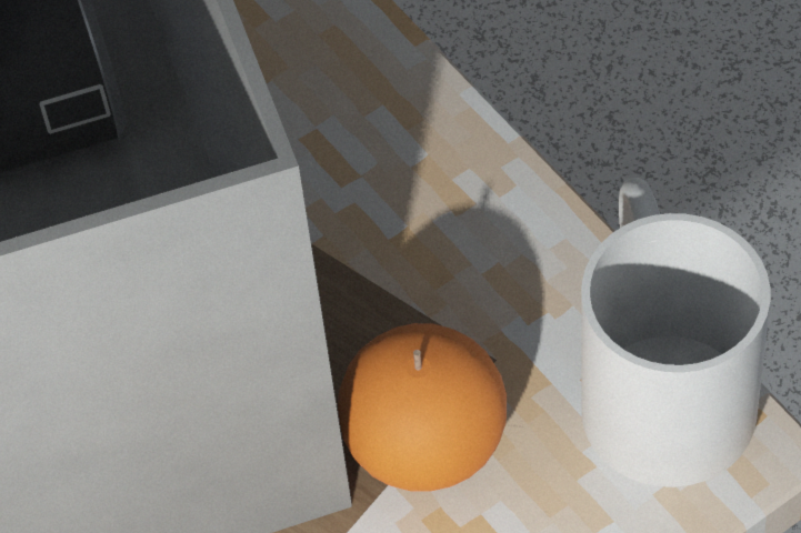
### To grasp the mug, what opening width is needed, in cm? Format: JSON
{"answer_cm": 6.6}

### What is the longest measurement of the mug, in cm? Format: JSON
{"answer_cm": 10.5}

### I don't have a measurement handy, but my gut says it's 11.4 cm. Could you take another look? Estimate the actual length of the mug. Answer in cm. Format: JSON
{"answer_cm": 10.5}

